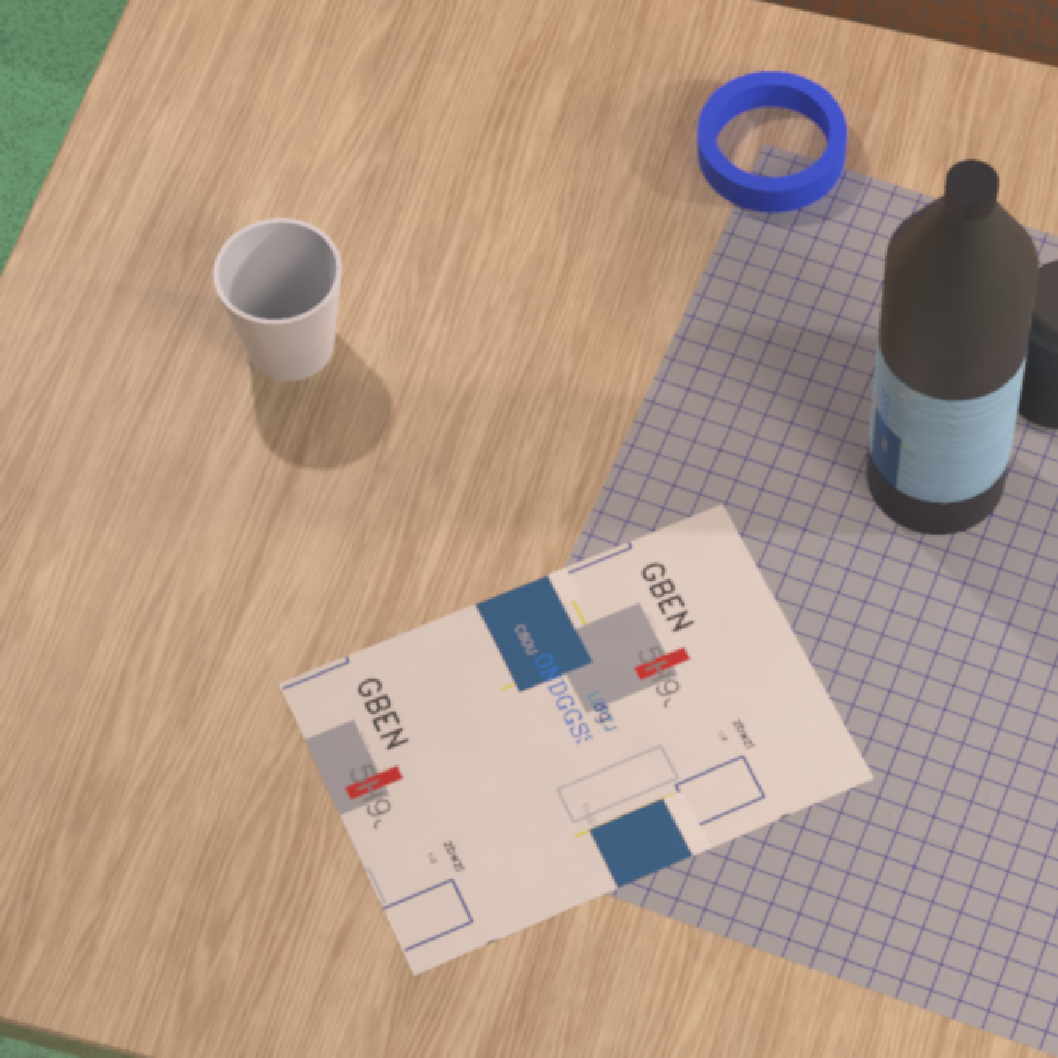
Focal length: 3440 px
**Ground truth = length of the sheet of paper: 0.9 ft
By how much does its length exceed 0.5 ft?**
0.4 ft

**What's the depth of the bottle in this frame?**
About 6 ft

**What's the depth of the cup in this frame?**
About 6.7 ft

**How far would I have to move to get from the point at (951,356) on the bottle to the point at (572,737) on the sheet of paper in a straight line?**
About 1 ft

